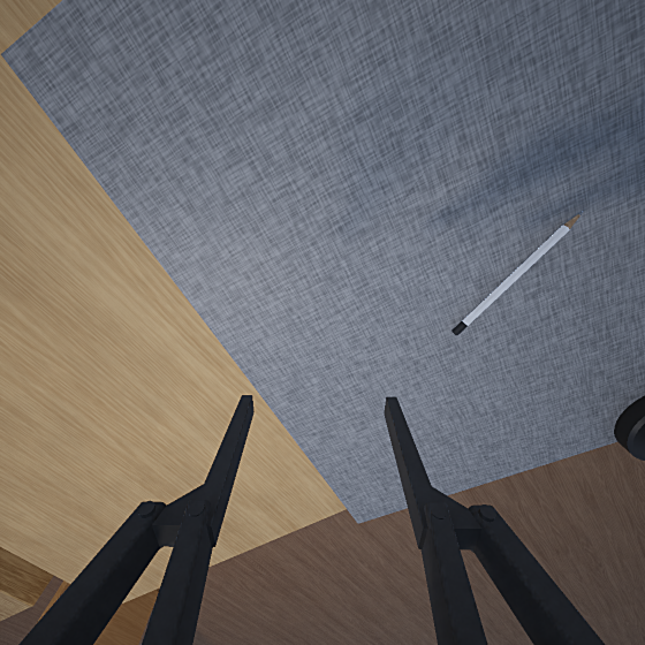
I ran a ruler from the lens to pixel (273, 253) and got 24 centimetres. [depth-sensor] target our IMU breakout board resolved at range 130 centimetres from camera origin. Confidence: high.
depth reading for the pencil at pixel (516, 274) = 24 centimetres.
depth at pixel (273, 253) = 24 centimetres.
